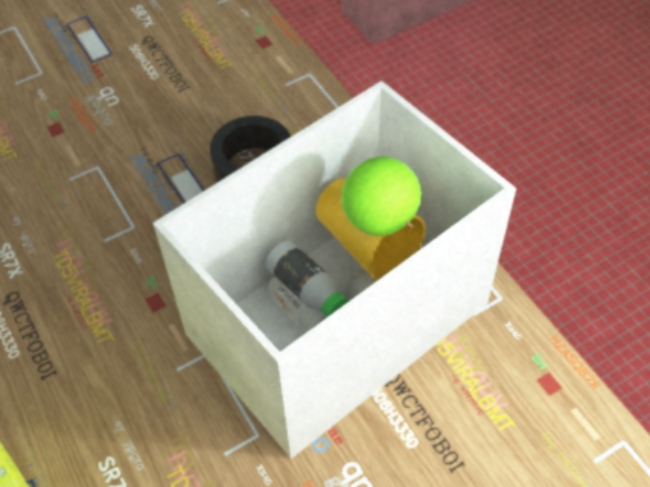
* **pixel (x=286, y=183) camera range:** 97 centimeters
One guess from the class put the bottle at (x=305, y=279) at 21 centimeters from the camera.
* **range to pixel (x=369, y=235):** 96 centimeters
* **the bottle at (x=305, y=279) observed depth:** 98 centimeters
